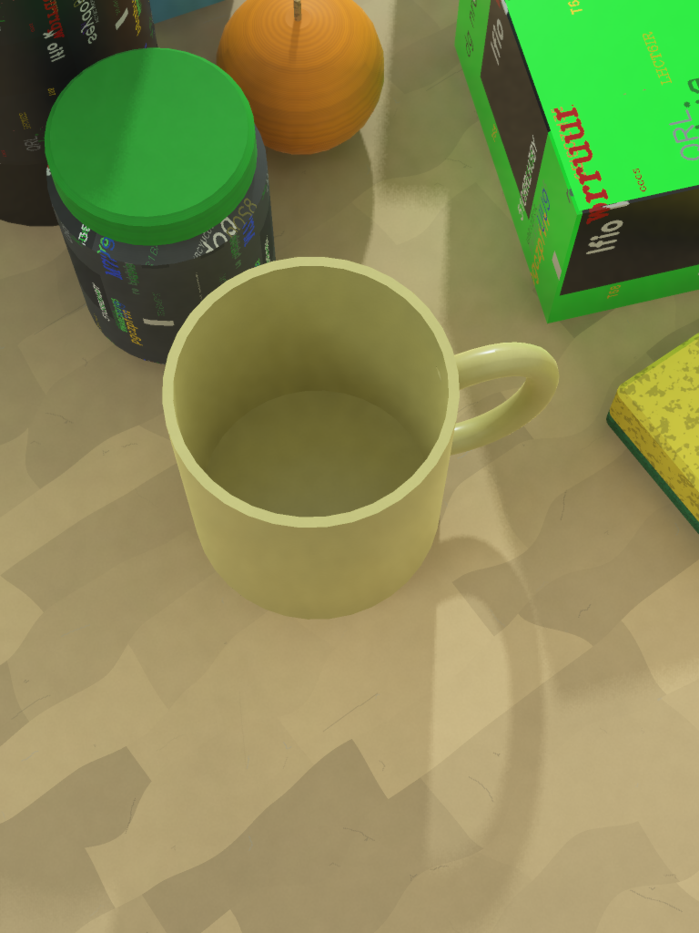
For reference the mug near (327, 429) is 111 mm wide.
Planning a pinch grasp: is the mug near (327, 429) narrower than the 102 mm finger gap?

no

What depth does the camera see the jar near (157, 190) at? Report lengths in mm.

489

